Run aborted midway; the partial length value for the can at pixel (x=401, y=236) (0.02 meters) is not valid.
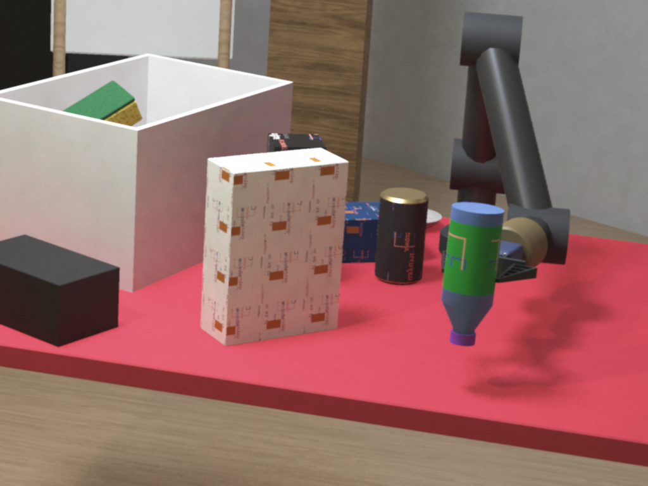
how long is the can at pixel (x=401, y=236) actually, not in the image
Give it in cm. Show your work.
Depth ≈ 241.7 cm
Endpoints: (397, 285), (405, 188)
Span in the image = √((405 − 397)² + (285 − 188)²) = 97 px
Focal length ≈ 1770 px
Real span = depth × span in the image / focal length = 241.7 × 97 / 1770 = 13.2 cm
